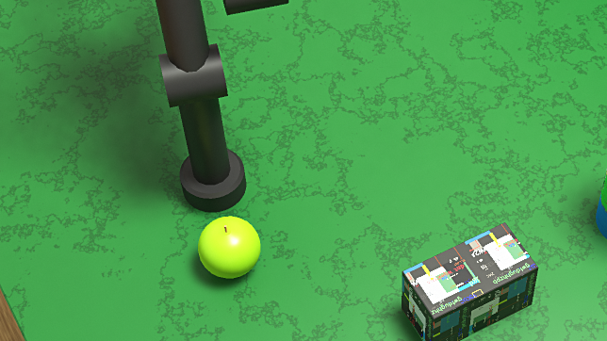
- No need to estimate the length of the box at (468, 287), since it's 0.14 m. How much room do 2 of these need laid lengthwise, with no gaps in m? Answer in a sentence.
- That comes to 0.28 m.
